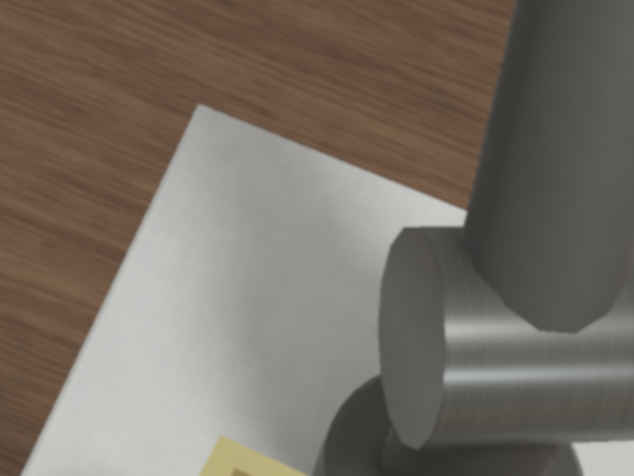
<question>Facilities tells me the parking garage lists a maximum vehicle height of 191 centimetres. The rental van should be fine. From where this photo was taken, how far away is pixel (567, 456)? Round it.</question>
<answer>137 centimetres.</answer>
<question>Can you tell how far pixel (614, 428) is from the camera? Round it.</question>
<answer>125 centimetres.</answer>
